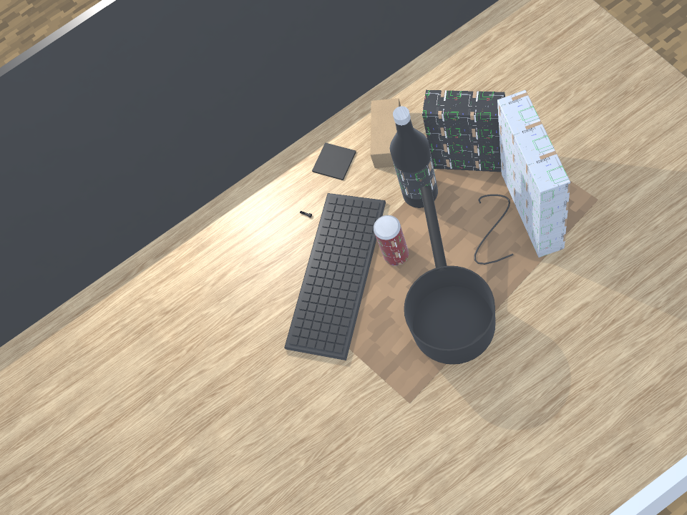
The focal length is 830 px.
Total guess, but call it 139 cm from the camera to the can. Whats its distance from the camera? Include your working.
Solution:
Physical size ≈ 5.2 cm
Edges: (379, 244), (404, 236)
Size in the image = √((404 − 379)² + (244 − 236)²) = 26 px
Distance = focal length × physical size / size in the image = 830 × 5.2 / 26 = 166.0 cm
